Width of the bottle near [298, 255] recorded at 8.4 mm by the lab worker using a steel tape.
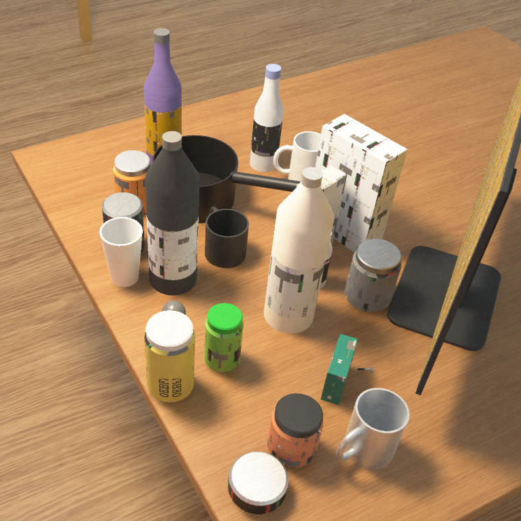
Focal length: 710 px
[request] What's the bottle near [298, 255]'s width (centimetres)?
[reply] It looks closer to 8.4 cm, so I'd double-check that 8.4 mm.
